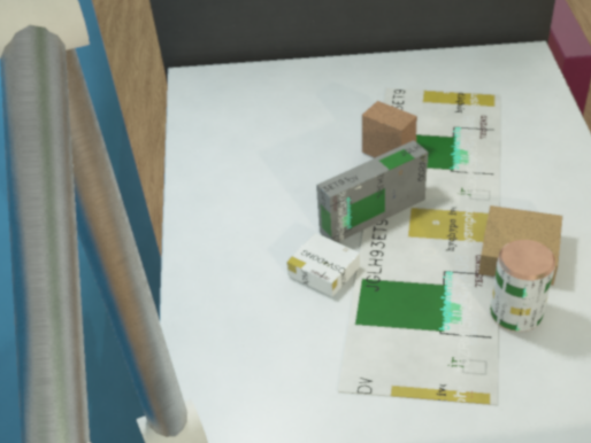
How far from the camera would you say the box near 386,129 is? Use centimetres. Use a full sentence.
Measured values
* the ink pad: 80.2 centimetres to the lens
The box near 386,129 sits 133.7 centimetres from the camera.
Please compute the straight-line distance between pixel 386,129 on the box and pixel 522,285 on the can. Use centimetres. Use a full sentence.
Taking depth into account, pixel 386,129 on the box and pixel 522,285 on the can are 40.4 centimetres apart.
